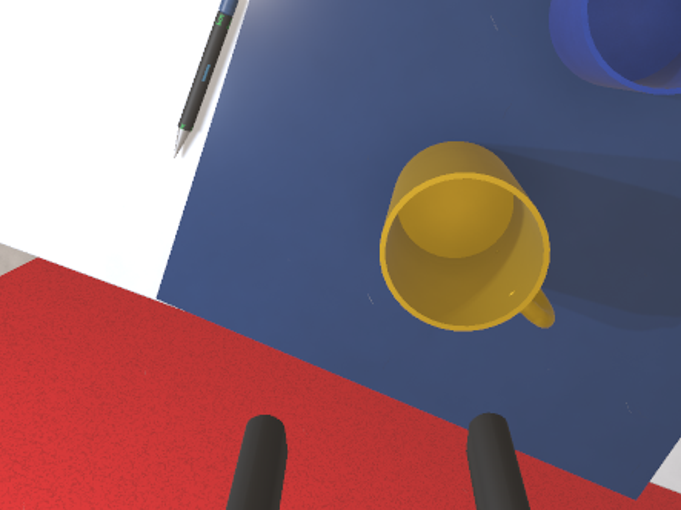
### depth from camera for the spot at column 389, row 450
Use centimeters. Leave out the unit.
92.5

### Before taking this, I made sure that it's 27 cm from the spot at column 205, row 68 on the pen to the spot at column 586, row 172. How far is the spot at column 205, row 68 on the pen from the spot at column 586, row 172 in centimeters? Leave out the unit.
27

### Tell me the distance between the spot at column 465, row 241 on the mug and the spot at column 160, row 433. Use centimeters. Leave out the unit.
60.9

